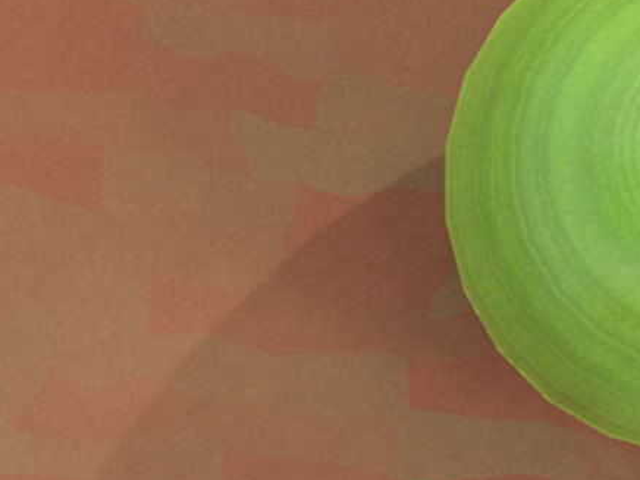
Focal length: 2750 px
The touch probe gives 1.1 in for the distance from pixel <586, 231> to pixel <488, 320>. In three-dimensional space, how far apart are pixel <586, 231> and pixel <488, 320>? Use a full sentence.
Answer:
The Euclidean distance from pixel <586, 231> to pixel <488, 320> measures 1.1 in.
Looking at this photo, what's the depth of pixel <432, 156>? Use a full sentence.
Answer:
The range from the camera to pixel <432, 156> is 16.3 in.
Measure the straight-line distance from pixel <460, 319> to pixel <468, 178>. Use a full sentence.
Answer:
Between pixel <460, 319> and pixel <468, 178>, the distance is 2 in.
